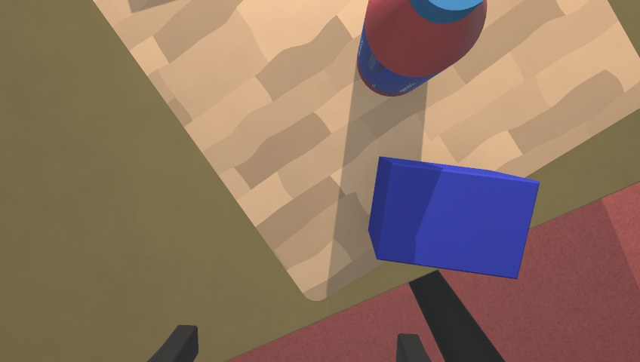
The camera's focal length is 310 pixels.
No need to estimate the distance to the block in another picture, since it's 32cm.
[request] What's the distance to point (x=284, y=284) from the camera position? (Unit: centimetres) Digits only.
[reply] 27.1
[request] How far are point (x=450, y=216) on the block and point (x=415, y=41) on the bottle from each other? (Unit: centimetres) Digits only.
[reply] 10.5
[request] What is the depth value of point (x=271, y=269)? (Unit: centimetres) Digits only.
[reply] 27
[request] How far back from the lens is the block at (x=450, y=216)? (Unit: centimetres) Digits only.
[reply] 18.8
